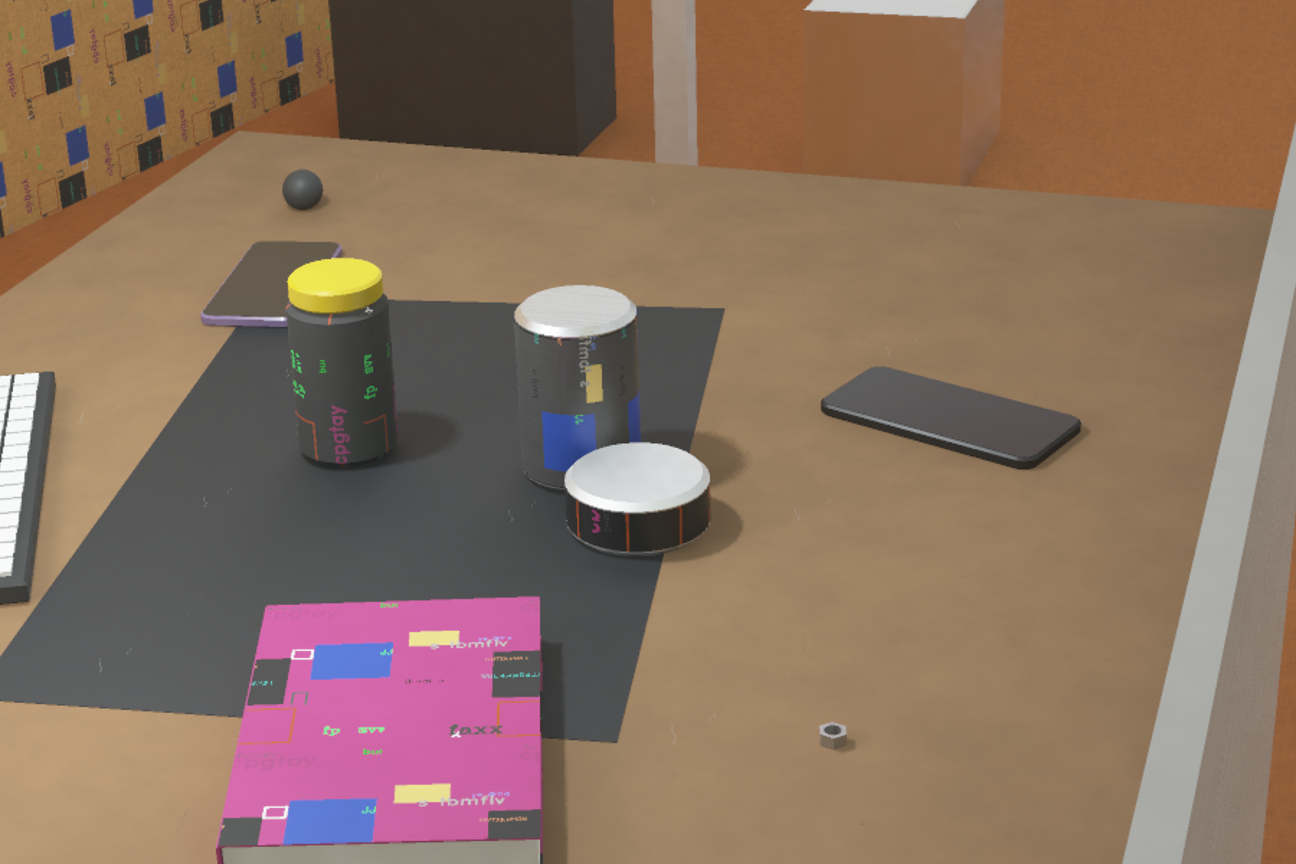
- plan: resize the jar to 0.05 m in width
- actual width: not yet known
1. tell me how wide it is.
The width across the jar works out to 0.06 m.
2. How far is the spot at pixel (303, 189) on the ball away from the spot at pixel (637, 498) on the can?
The vector from the spot at pixel (303, 189) on the ball to the spot at pixel (637, 498) on the can has a length of 0.64 m.
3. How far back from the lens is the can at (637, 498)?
The depth of the can at (637, 498) is 1.33 m.
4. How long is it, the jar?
The span of the jar along its longest direction is 0.13 m.
